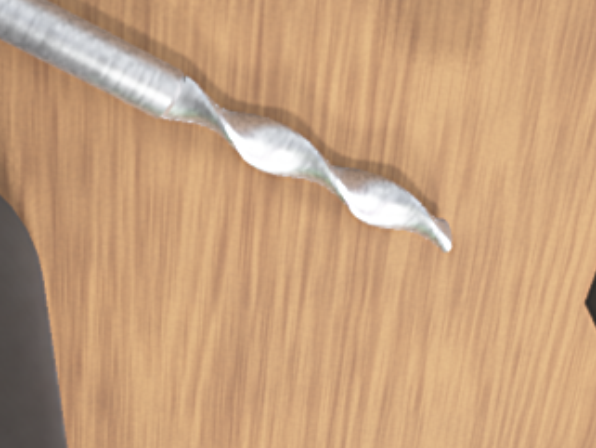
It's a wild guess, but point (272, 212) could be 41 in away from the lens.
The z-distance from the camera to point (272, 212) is 6.5 in.
